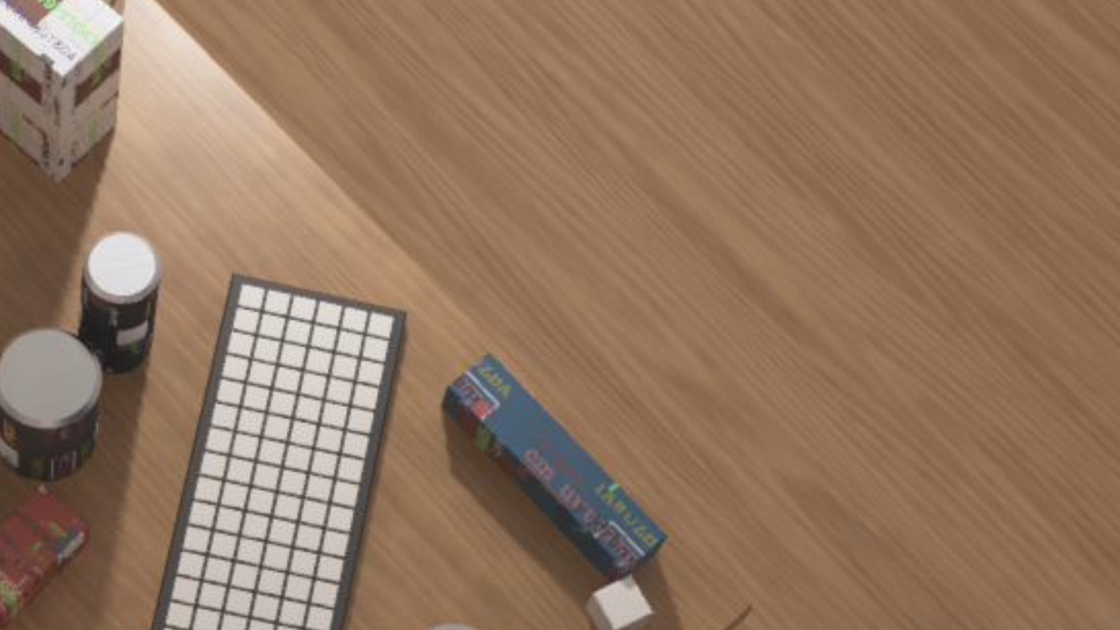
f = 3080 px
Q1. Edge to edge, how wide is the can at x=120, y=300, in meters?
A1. 0.05

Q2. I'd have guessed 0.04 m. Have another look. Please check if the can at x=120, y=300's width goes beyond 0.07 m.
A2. No.

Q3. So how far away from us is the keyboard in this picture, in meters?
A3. 2.14

